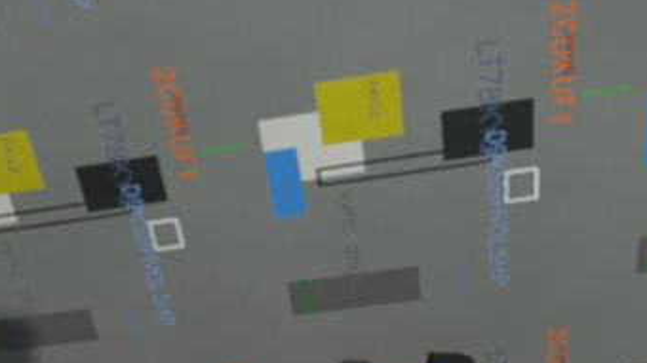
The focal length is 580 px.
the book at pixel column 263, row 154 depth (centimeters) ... 11
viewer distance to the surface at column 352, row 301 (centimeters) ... 12.8
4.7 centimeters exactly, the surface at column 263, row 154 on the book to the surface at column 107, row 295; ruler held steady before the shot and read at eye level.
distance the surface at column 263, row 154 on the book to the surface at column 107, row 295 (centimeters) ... 4.7
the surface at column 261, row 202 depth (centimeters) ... 11.6
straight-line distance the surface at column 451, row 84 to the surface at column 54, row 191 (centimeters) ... 7.9
